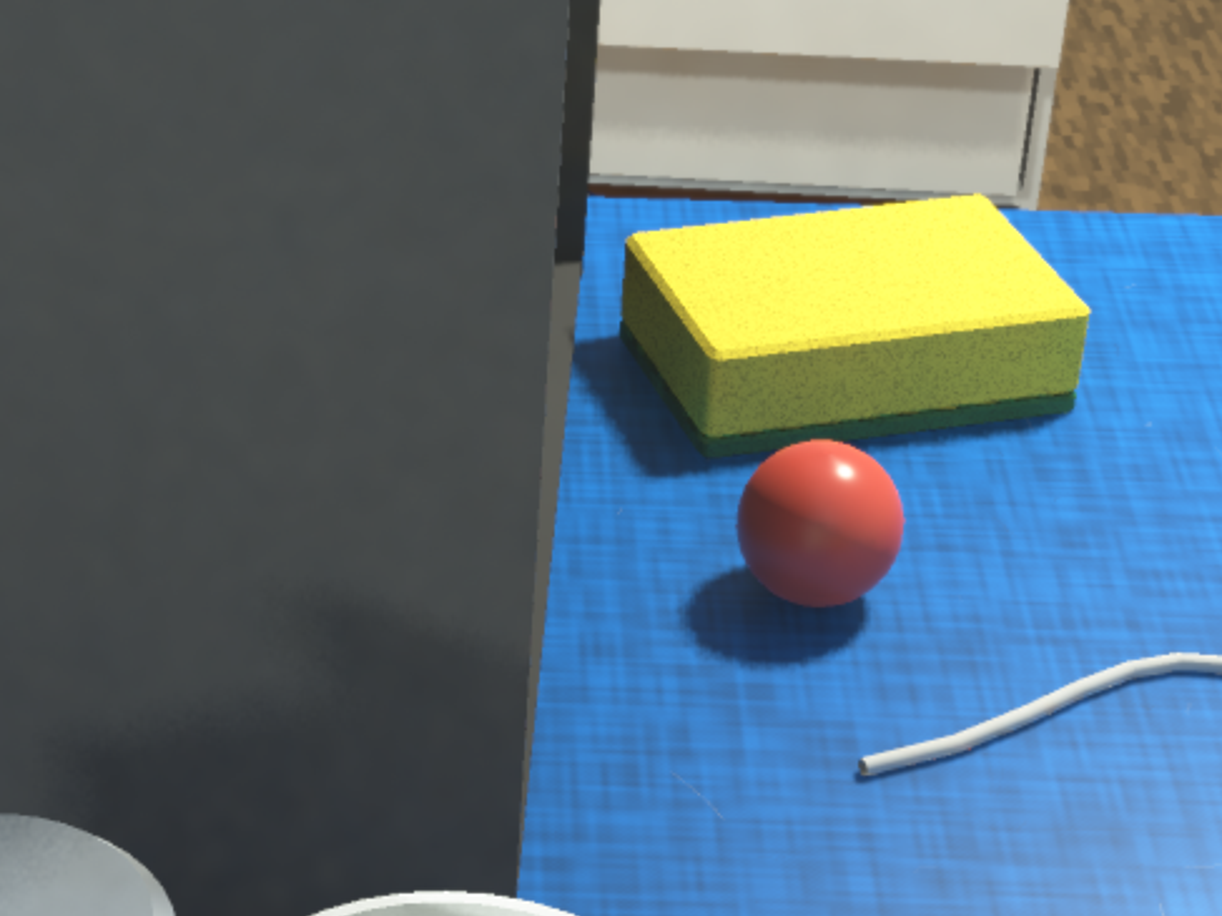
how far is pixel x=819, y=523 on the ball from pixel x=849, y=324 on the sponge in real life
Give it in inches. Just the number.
4

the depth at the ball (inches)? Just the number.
33.1

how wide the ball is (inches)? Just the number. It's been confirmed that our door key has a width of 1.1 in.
1.6

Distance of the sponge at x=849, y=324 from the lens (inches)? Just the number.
36.4

